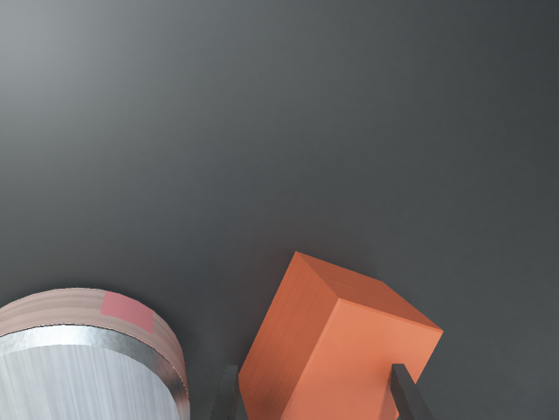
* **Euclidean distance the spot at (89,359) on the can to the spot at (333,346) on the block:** 79 mm
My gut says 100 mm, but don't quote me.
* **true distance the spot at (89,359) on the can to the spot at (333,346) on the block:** 79 mm
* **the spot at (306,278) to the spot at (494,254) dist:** 118 mm
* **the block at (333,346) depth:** 137 mm
